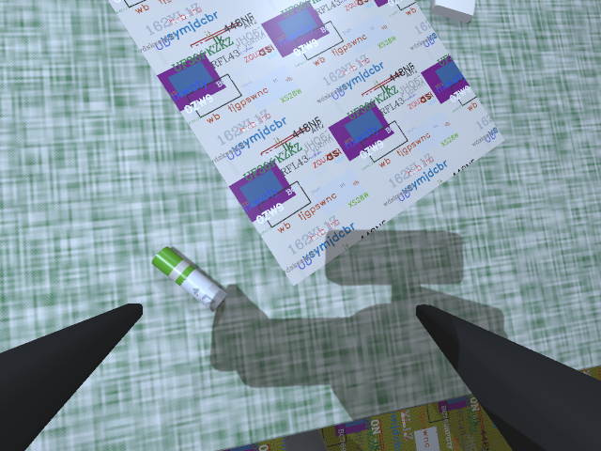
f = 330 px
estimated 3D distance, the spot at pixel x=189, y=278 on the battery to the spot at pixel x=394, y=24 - 25 cm
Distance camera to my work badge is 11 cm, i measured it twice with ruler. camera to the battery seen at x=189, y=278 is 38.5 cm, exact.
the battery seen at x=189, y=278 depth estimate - 38.5 cm
